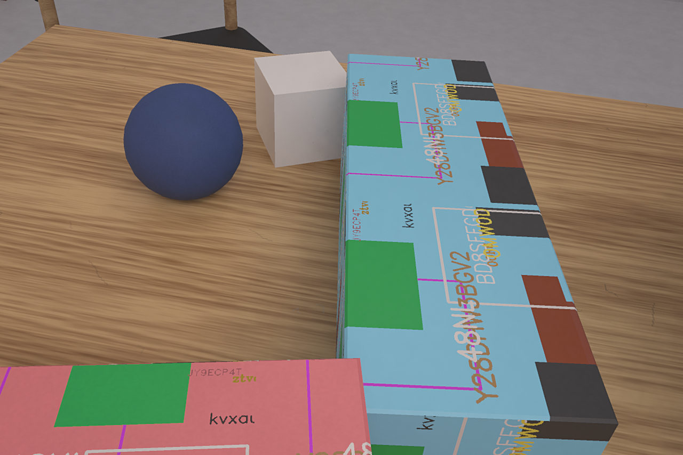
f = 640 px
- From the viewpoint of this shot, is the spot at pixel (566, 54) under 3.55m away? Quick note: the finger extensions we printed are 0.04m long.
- yes
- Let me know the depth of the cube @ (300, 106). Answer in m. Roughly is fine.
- ~0.33m
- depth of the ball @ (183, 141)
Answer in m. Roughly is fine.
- ~0.29m
